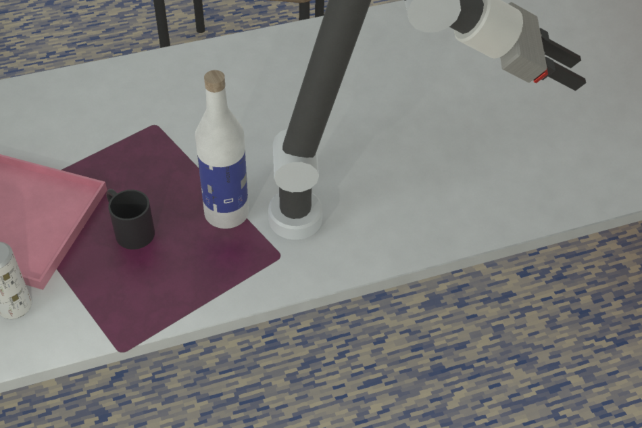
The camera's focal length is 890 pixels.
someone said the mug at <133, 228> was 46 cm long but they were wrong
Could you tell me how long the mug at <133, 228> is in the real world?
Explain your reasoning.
Depth ≈ 146.1 cm
Edges: (126, 190), (137, 248)
Size in pixels = √((137 − 126)² + (248 − 190)²) = 59 px
Physical size = depth × size in pixels ÷ focal length = 146.1 × 59 ÷ 890 = 9.7 cm
